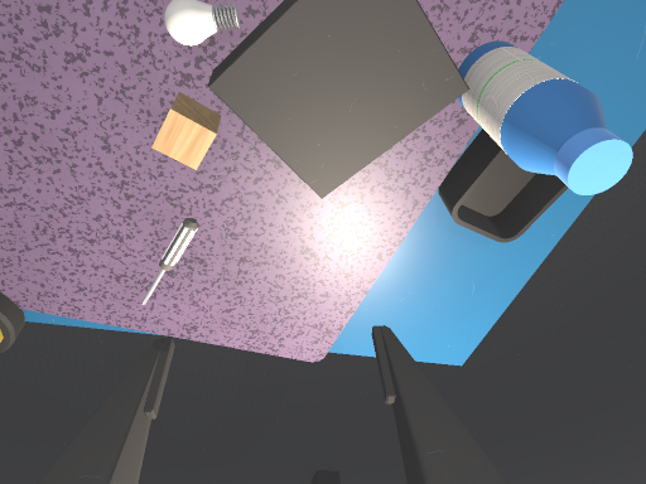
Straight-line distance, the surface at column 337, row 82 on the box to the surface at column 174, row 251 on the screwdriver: 19.8 cm.
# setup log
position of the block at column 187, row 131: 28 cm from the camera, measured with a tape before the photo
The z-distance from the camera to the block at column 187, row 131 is 28 cm.
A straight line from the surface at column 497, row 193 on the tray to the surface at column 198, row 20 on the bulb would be 27.2 cm long.
